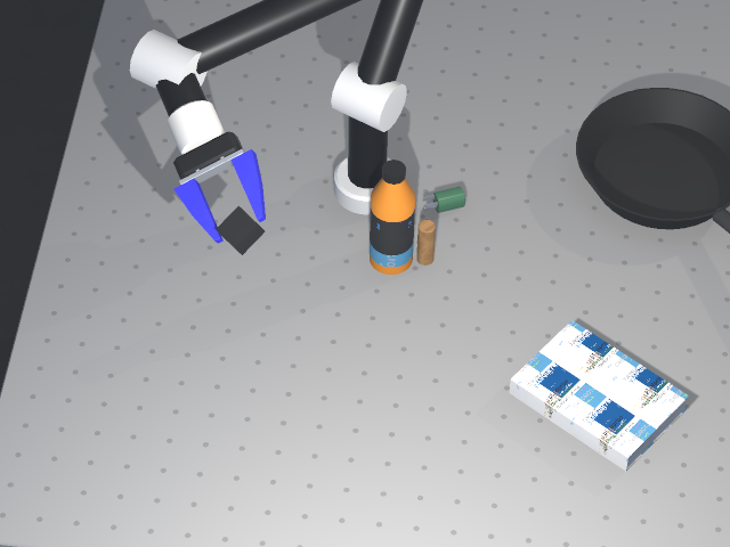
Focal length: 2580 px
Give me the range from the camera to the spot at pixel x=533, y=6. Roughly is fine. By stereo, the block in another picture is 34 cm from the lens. 366 cm.
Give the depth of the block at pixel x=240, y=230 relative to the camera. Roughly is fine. 309 cm.
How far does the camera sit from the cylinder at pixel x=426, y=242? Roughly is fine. 331 cm.
